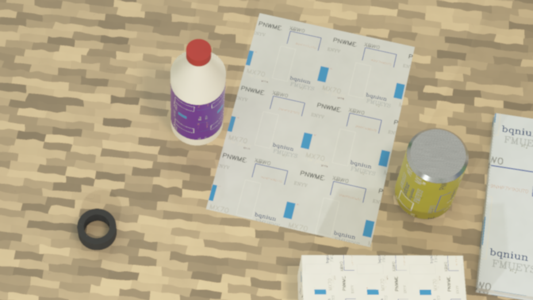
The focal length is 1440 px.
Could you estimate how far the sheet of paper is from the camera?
~185 centimeters
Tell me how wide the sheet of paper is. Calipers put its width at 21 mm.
It looks closer to 21 centimeters, so I'd double-check that 21 mm.
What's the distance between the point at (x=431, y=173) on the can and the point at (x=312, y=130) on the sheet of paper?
~20 centimeters
